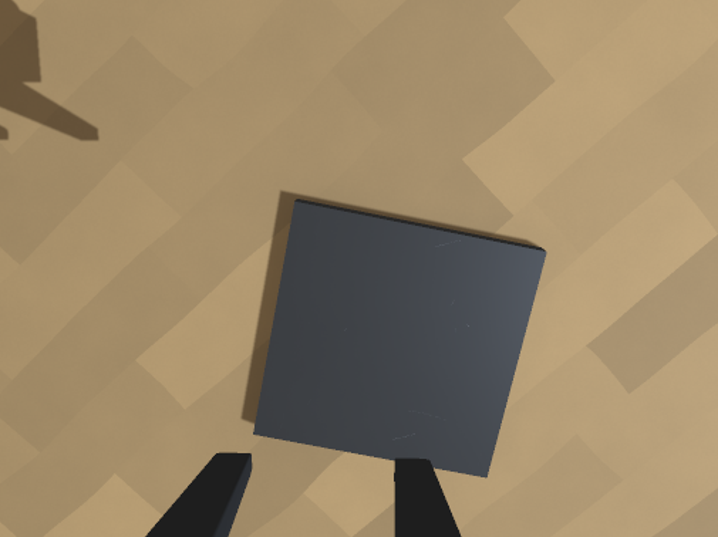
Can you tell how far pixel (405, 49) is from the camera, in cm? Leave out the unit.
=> 20.8
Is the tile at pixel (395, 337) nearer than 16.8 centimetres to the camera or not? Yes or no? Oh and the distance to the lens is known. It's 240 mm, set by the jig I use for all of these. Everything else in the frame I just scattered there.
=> no
